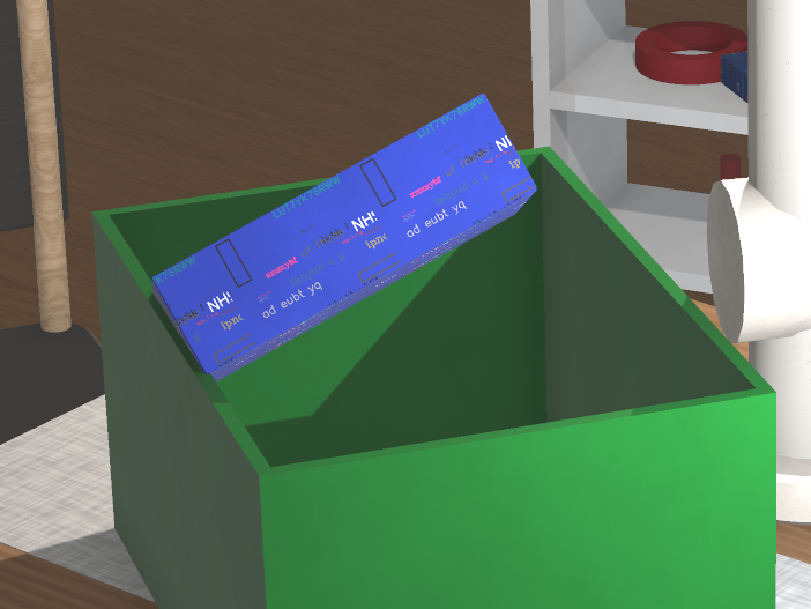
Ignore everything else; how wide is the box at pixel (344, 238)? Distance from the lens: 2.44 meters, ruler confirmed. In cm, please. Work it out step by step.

Depth ≈ 244.0 cm (as stated)
Opposite edges: (315, 187), (374, 292)
Apparent size = √((374 - 315)² + (292 - 187)²) = 120 px
Focal length ≈ 4290 px
Physical size = depth × apparent size / focal length = 244.0 × 120 / 4290 = 6.8 cm
